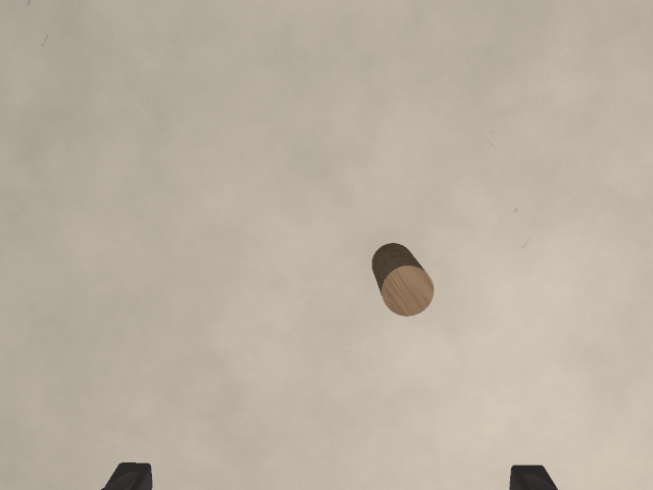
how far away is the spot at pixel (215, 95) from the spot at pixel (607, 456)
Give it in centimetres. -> 31.7 centimetres.
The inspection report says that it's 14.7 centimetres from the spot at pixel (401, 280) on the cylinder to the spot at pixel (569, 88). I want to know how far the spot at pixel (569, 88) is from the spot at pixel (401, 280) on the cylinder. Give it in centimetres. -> 14.7 centimetres.
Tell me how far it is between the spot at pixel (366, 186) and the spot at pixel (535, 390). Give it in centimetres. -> 15.9 centimetres.
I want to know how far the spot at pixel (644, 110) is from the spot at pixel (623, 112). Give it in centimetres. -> 1.1 centimetres.
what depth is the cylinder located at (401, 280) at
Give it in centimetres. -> 25.1 centimetres.
